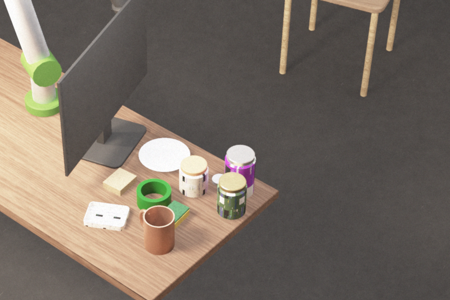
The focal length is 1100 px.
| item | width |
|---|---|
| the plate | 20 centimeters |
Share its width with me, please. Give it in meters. It's 0.2 metres, as stated.
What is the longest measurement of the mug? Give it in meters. 0.17 metres.
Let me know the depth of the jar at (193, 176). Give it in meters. The camera is 4.09 metres from the jar at (193, 176).
